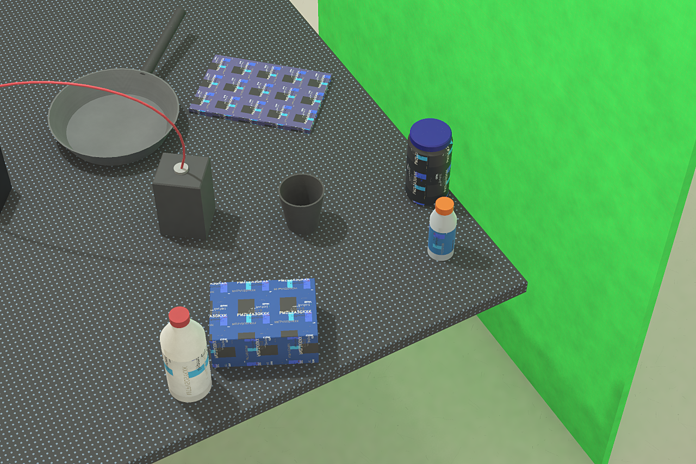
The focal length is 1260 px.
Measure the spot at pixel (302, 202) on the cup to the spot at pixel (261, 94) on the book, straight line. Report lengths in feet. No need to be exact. 1 ft or so.
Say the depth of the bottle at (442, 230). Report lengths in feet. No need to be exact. Depth: 7 ft.
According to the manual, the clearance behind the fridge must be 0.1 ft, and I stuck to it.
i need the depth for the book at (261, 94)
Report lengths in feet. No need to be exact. Roughly 8 ft.
